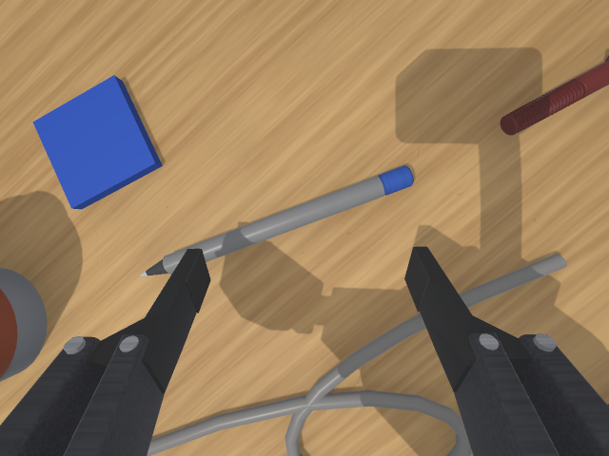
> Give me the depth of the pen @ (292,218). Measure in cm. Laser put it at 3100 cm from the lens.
3100 cm can't be right. It looks like about 13.4 cm.
